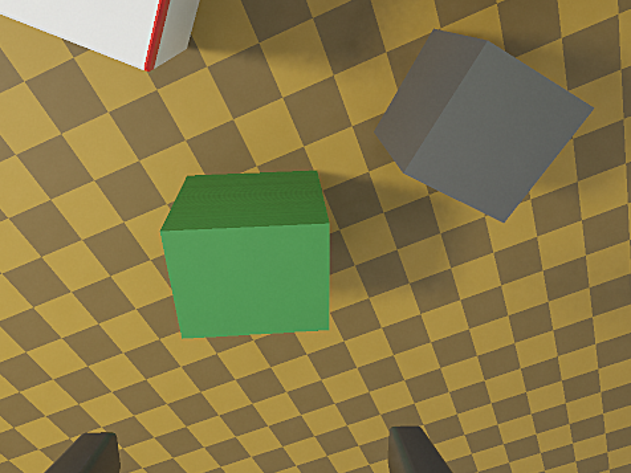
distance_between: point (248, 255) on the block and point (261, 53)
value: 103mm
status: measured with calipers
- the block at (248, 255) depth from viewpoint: 199mm
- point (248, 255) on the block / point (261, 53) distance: 103mm
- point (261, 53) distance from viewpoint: 221mm
